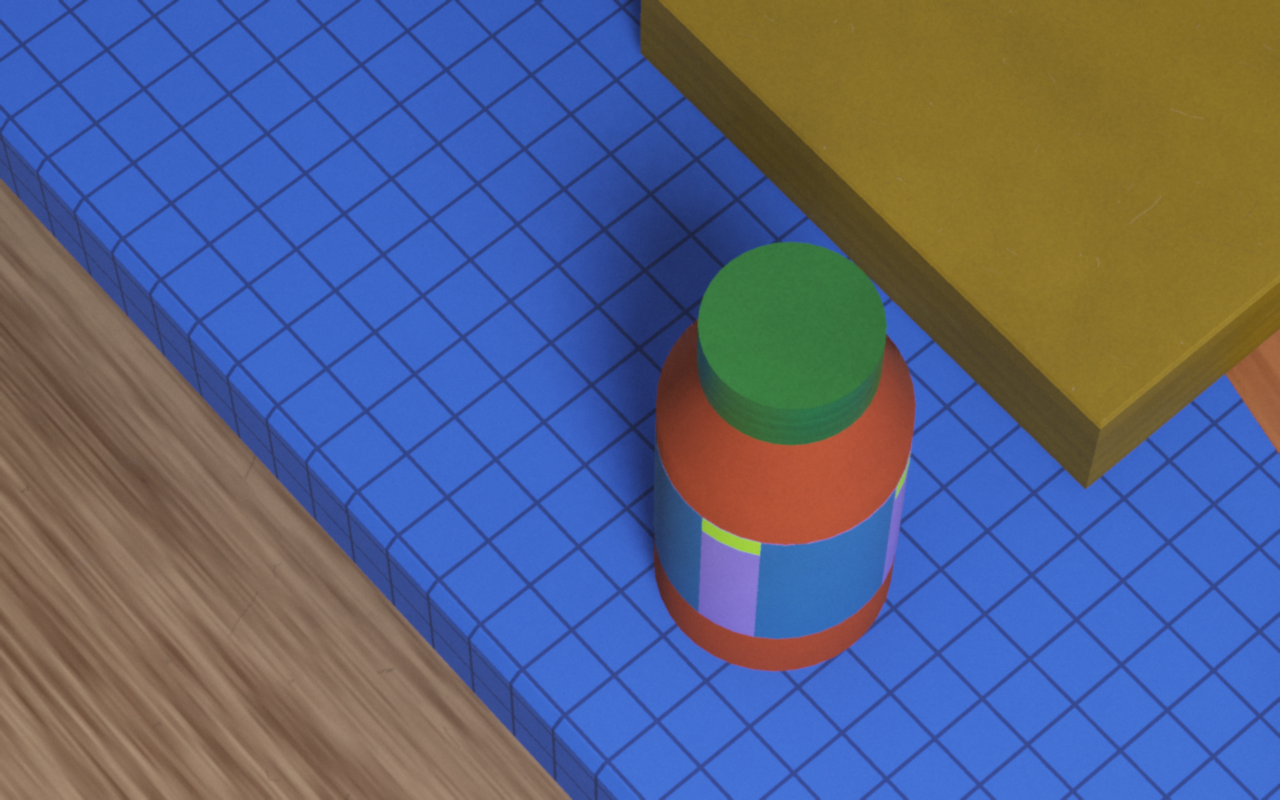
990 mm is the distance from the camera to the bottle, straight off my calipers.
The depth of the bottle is 990 mm.
